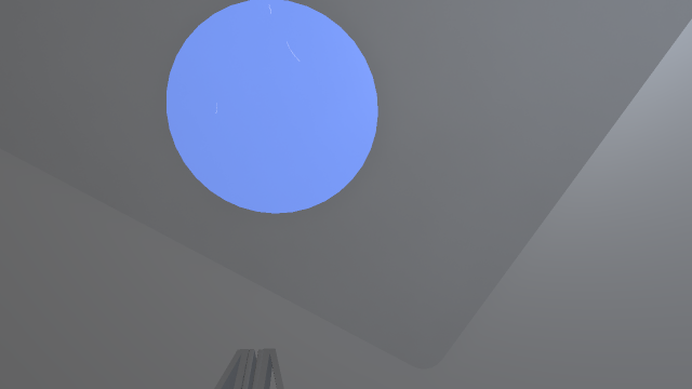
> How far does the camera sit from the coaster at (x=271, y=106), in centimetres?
Roughly 21.4 centimetres.
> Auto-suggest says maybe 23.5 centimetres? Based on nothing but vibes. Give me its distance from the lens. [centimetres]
Roughly 21.4 centimetres.
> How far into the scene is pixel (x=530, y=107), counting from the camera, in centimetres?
Roughly 21.7 centimetres.
